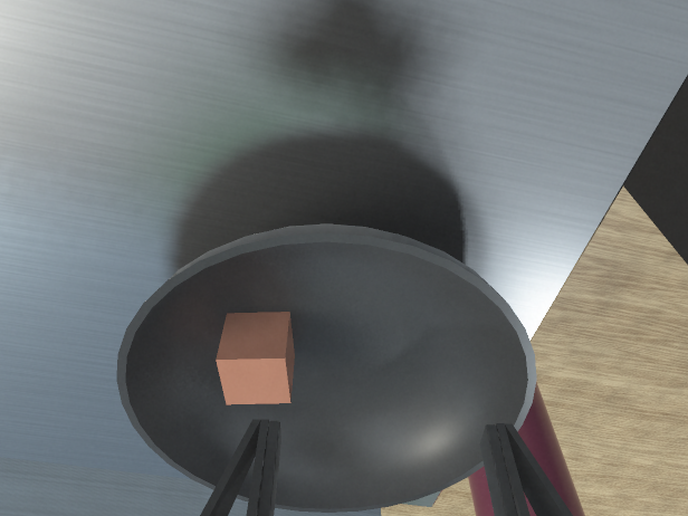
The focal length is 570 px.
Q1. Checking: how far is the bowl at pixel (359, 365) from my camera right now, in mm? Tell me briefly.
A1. Around 240 millimetres.

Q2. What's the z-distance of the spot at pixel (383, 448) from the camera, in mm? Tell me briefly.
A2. Roughly 254 millimetres from the viewpoint.

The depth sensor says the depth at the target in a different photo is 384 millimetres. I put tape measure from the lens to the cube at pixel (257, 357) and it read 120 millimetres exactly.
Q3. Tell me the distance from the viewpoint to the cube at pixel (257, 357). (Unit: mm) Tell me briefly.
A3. The camera is 120 millimetres from the cube at pixel (257, 357).

